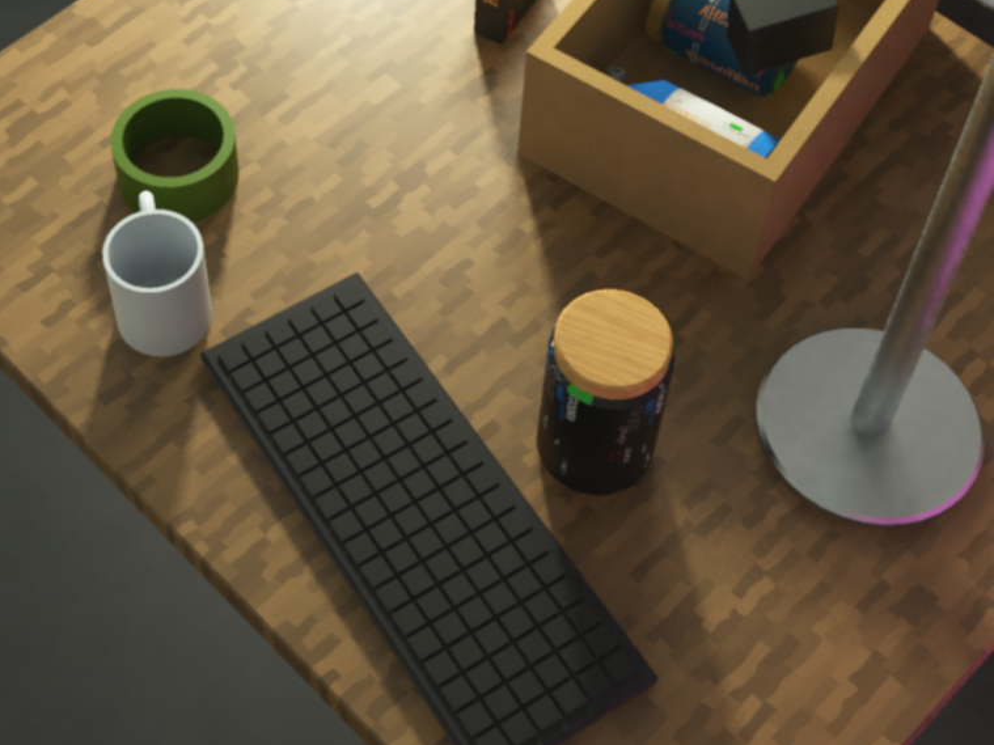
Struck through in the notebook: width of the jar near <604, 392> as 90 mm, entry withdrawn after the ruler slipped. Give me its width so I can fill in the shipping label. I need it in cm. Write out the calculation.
Depth ≈ 116.5 cm
Edges: (543, 380), (664, 404)
Apparent span = sqrt((664 - 543)^2 + (404 - 380)^2) = 123 px
Focal length ≈ 1850 px
Actual span = depth * apparent span / focal length = 116.5 * 123 / 1850 = 7.7 cm
